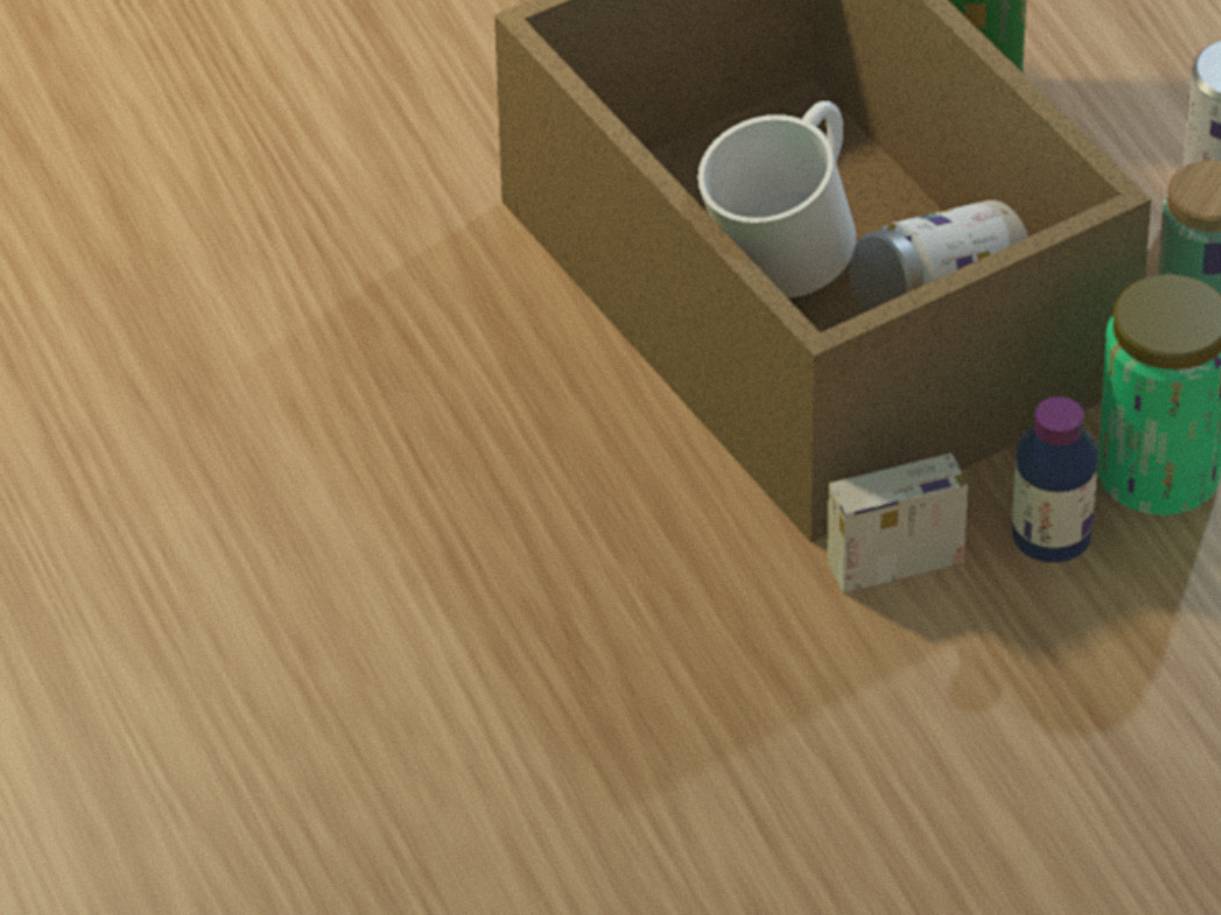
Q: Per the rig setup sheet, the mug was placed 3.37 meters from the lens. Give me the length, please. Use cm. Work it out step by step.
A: Distance ~ 337.0 cm (given)
Opposite edges: (762, 117), (805, 294)
Apparent size = sqrt((805 - 762)**2 + (294 - 117)**2) = 182 px
Focal length ~ 5260 px
True size = distance * apparent size / focal length = 337.0 * 182 / 5260 = 11.7 cm
